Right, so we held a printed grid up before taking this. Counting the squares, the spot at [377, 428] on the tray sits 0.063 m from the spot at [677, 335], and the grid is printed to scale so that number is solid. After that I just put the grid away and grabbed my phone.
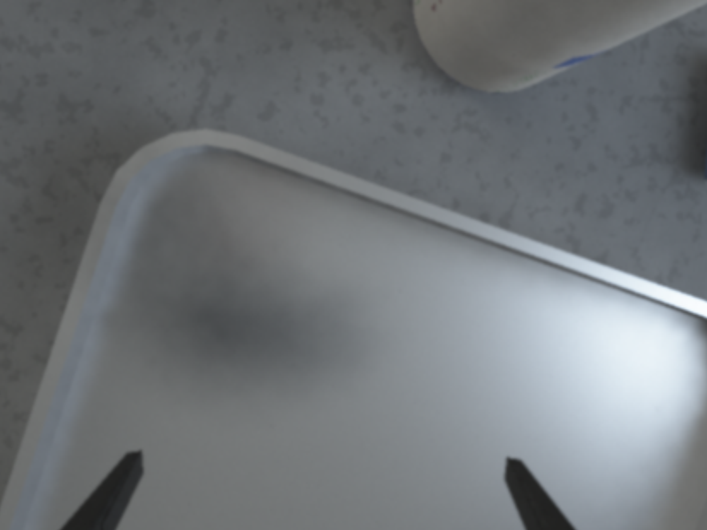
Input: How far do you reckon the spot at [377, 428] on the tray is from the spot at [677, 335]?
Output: 0.063 m.
